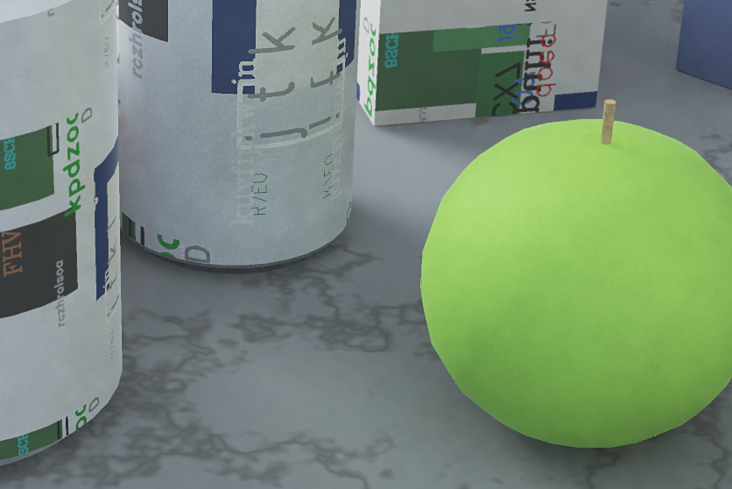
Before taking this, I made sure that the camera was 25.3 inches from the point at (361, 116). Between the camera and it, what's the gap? 25.3 inches
